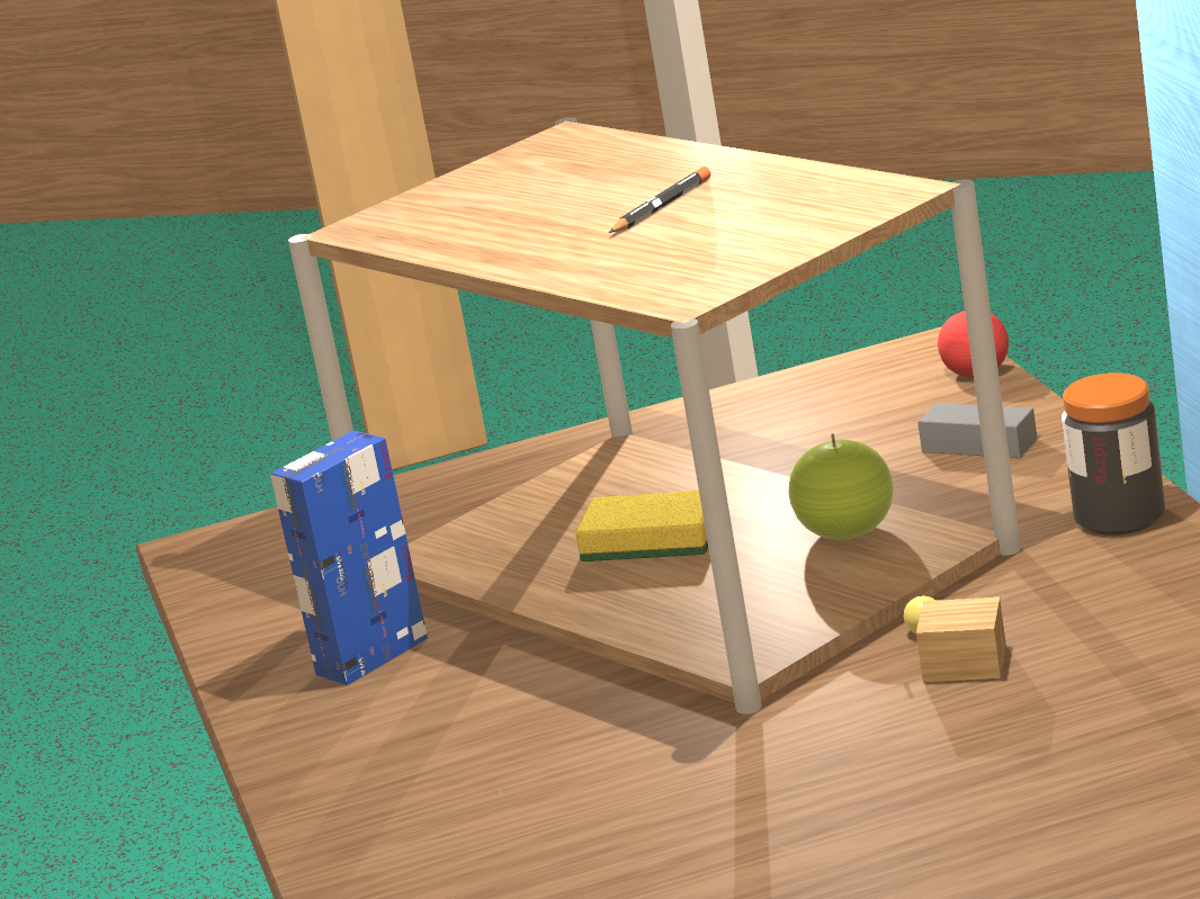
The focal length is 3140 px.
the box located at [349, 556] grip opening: 10 centimeters
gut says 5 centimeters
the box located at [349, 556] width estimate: 10 centimeters
